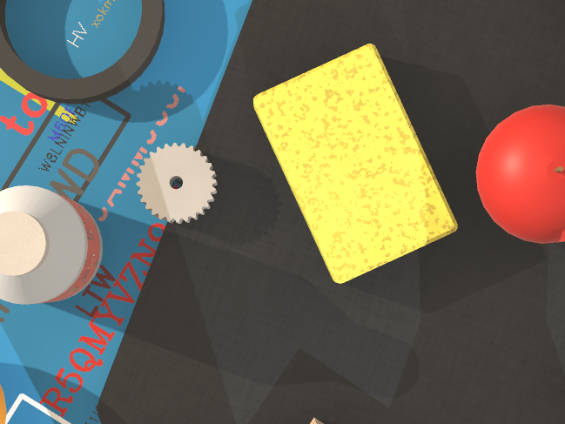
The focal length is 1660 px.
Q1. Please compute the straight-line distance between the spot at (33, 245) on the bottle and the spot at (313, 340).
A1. approx. 18.8 cm

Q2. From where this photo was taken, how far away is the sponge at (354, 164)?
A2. approx. 85.8 cm

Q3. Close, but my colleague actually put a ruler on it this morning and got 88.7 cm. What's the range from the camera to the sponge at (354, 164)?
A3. 88.7 cm

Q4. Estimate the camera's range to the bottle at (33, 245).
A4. approx. 79.3 cm

